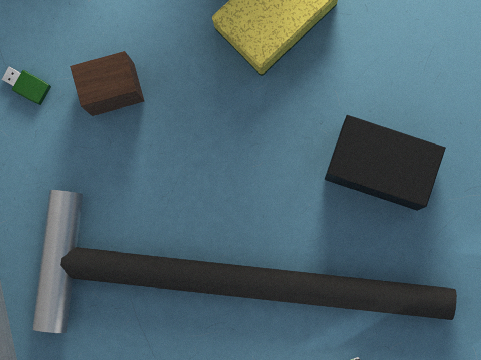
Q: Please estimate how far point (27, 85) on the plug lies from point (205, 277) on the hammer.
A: 8.3 inches
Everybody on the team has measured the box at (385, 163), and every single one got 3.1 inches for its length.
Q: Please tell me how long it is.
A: 3.1 inches
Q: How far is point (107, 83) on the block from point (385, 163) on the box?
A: 8.6 inches
